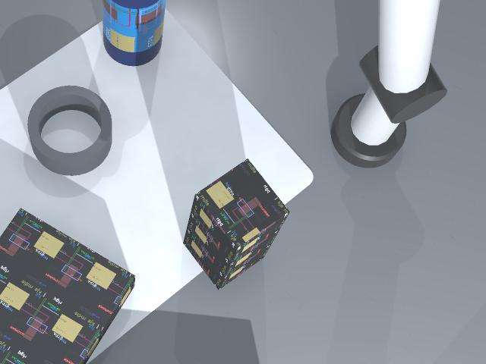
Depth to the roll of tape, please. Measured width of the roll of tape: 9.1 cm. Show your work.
True size ≈ 9.1 cm (from the question)
Edge pixels: (28, 130), (112, 130)
Size in pixels = 112 - 28 = 84 px
Focal length ≈ 960 px
Depth = focal length · true size / size in pixels = 960 · 9.1 / 84 = 104.0 cm
